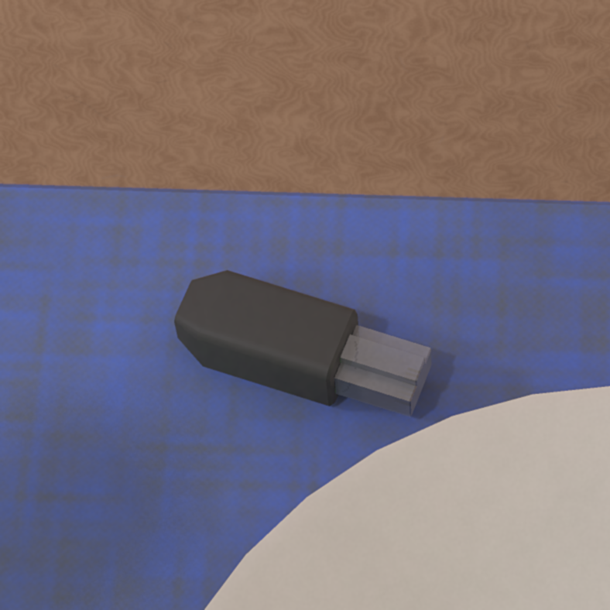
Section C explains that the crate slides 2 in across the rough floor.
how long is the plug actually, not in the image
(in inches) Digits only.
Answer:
1.9
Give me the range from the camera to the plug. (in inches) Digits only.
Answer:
18
